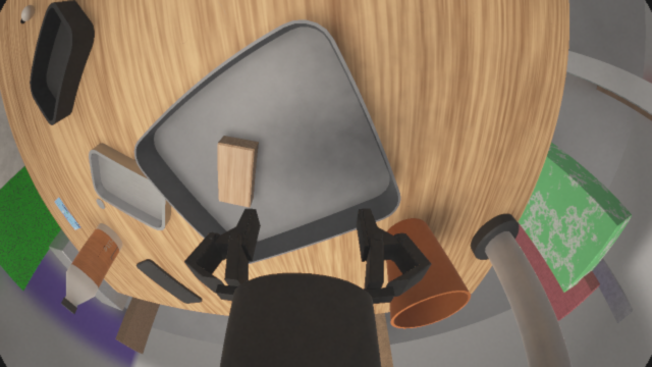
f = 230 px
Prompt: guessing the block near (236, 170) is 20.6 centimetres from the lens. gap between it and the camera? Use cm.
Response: roughly 19.9 centimetres

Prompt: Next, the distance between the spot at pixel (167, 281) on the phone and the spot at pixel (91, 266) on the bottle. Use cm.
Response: roughly 16.5 centimetres

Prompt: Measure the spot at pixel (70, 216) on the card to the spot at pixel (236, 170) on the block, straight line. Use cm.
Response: roughly 48.8 centimetres

